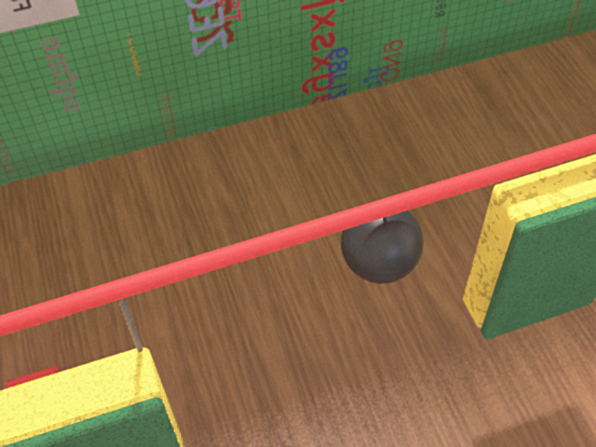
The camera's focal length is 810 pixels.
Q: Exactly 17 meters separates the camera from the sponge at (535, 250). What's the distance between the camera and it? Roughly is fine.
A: That 17 meters doesn't fit this picture. I'd estimate 0.35 meters.
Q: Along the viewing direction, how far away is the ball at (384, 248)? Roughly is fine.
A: 0.33 meters
